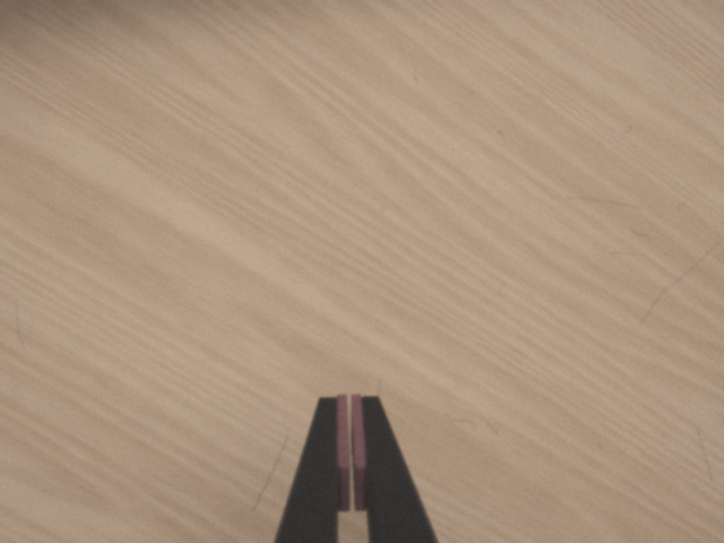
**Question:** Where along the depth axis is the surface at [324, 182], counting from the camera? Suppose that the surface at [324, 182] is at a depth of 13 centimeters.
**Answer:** 13 centimeters

